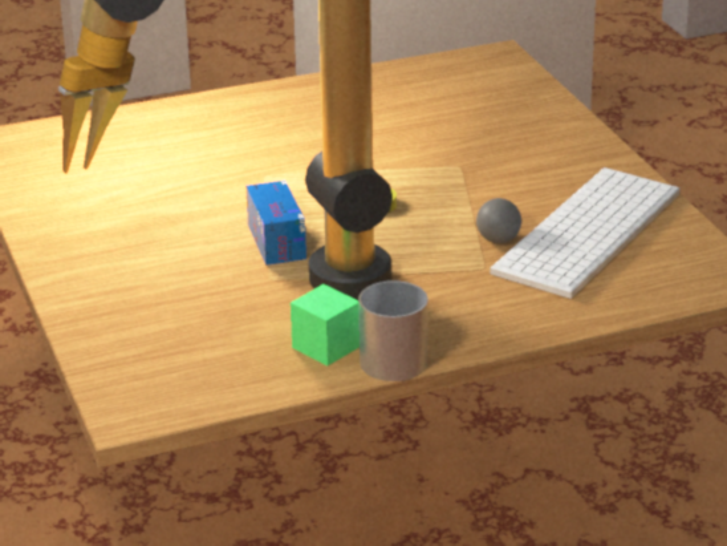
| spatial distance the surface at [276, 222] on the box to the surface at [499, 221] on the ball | 32 centimetres |
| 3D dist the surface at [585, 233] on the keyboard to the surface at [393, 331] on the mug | 46 centimetres |
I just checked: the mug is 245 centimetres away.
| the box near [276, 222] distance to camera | 271 centimetres |
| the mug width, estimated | 9 centimetres |
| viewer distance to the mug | 245 centimetres |
